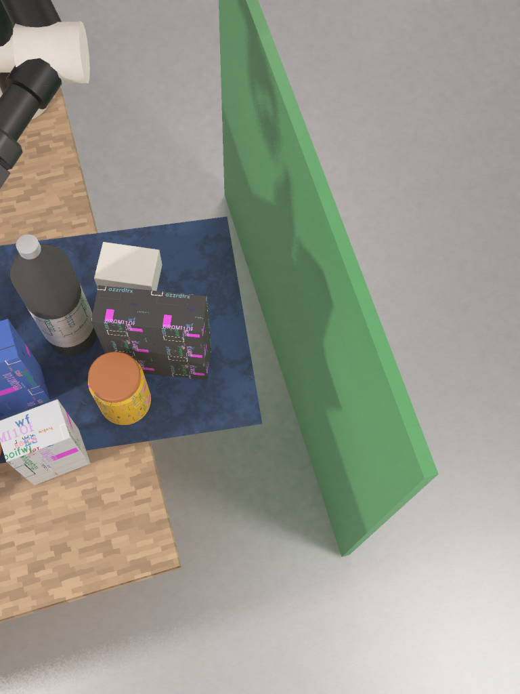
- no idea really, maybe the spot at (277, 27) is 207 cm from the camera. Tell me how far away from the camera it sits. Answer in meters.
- I'd say 2.429 m.
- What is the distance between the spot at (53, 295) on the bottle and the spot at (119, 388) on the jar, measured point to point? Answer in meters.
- My estimate is 0.169 m.
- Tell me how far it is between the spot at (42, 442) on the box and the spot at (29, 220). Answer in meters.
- Approximately 0.5 m.
